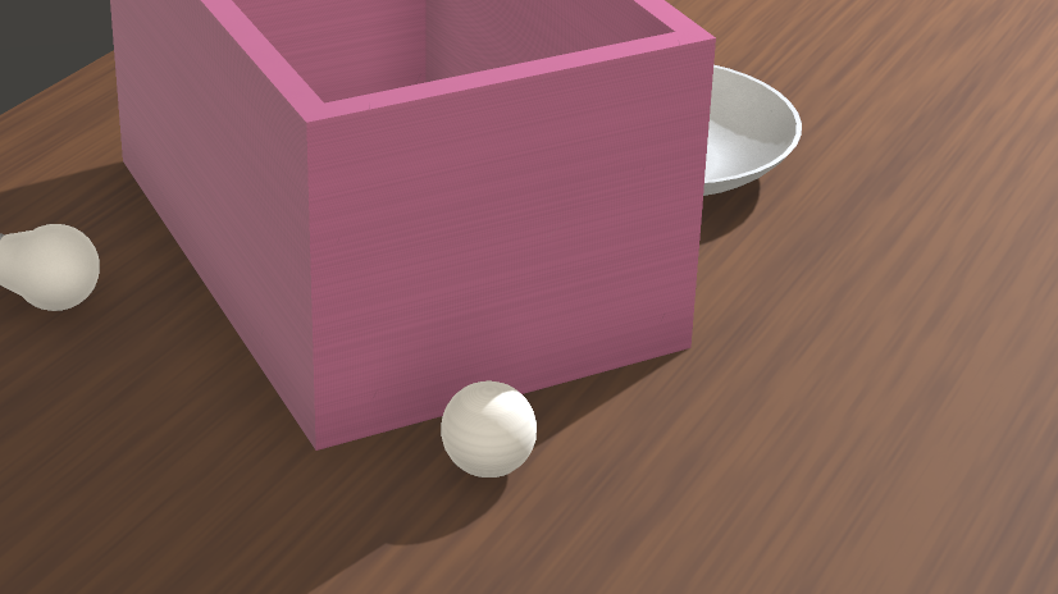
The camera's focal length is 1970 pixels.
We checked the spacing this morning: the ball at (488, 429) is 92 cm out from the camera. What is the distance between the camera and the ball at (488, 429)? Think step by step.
Depth ≈ 92.0 cm (as stated)
There's nothing to calculate: the depth is 92.0 cm.
